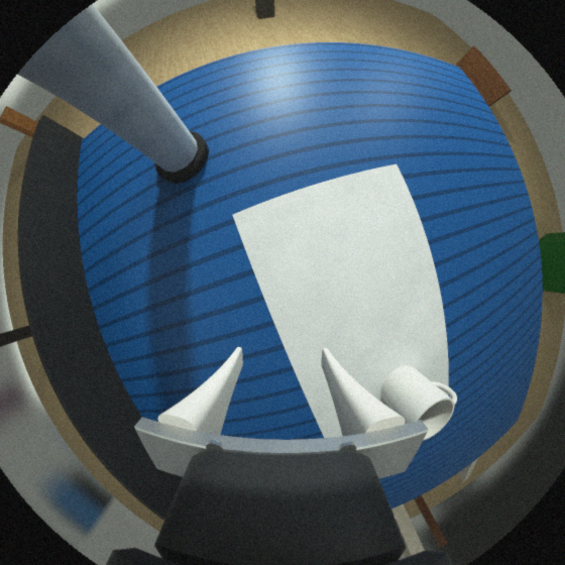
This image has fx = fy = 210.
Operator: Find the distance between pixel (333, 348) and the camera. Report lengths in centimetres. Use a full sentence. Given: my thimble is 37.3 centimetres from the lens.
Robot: Pixel (333, 348) sits 29.4 centimetres from the camera.
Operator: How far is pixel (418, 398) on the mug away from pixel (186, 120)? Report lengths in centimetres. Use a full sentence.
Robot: Taking depth into account, pixel (418, 398) on the mug and pixel (186, 120) are 57 centimetres apart.
